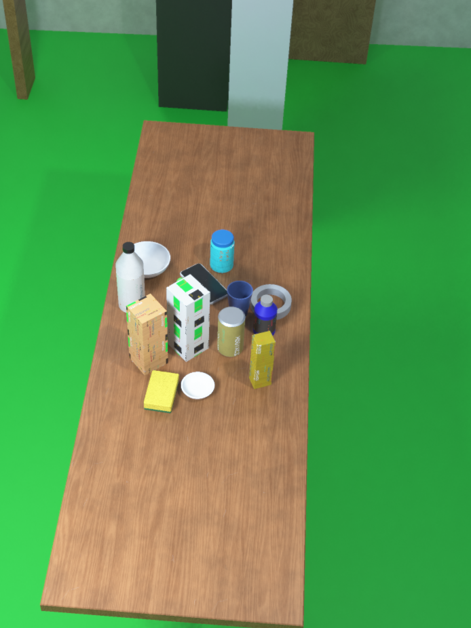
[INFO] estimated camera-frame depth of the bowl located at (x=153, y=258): 8.9 ft
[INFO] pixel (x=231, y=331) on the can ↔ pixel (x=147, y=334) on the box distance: 0.7 ft
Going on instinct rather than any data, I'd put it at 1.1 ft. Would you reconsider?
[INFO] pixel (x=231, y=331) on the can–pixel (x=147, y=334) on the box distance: 0.7 ft
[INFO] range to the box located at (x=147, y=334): 7.7 ft
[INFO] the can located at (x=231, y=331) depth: 7.9 ft
